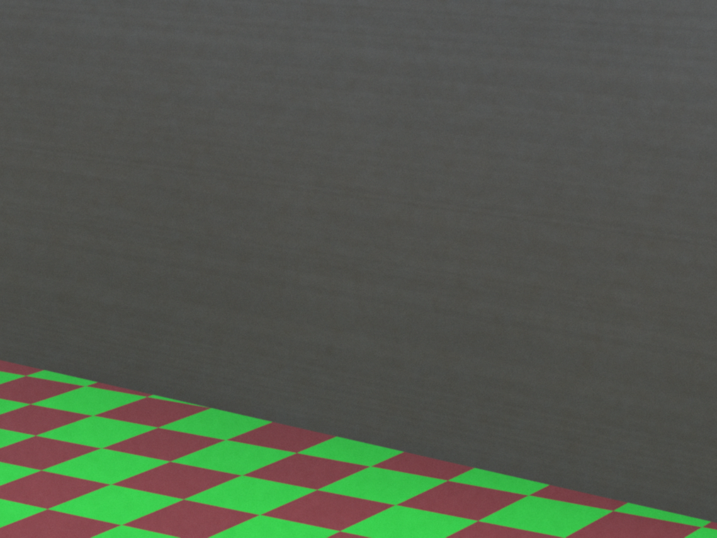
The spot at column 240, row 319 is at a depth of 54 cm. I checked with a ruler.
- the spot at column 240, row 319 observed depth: 54 cm
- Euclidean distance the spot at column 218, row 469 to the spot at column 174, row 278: 7 cm
